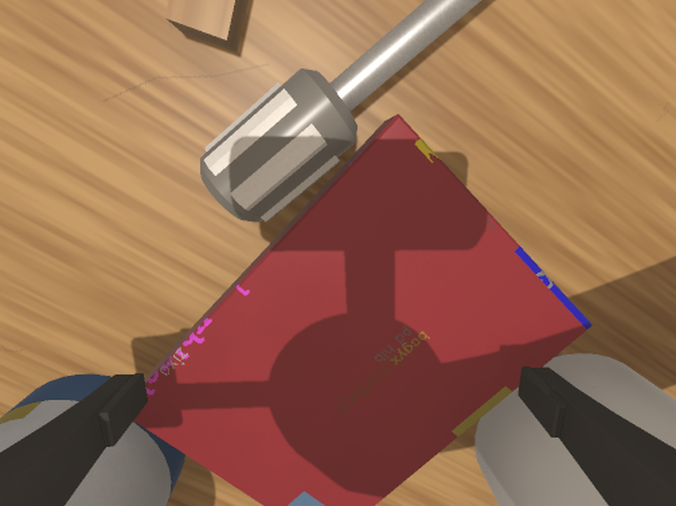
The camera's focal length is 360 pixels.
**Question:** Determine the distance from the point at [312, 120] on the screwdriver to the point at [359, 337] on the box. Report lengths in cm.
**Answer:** Estimated: 6.5cm.

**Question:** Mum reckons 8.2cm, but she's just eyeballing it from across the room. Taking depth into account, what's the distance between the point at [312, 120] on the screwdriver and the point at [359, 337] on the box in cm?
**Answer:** 6.5cm

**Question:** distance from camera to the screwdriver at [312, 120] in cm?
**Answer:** I'd estimate 9.1cm.

